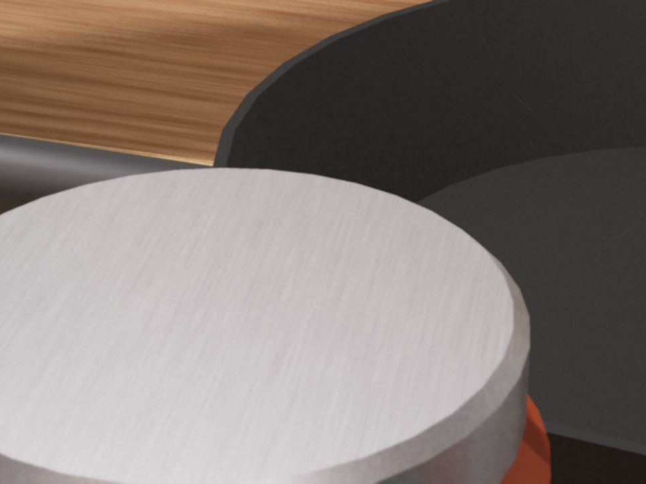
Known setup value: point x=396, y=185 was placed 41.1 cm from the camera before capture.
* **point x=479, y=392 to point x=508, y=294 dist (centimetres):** 1.8
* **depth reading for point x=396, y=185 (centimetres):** 41.1
